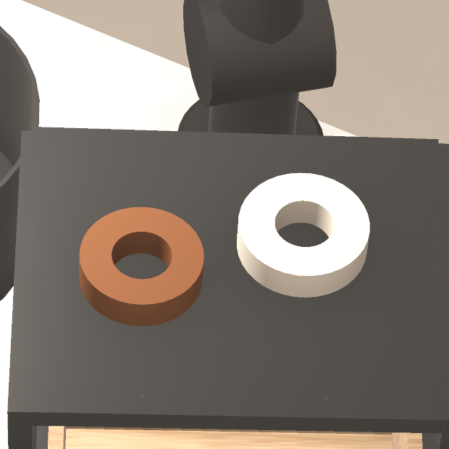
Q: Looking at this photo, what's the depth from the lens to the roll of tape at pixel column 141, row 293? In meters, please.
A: 1.53 m
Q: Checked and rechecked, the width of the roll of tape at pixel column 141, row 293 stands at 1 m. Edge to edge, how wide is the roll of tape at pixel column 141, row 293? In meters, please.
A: 1 m can't be right. It looks like about 0.07 m.
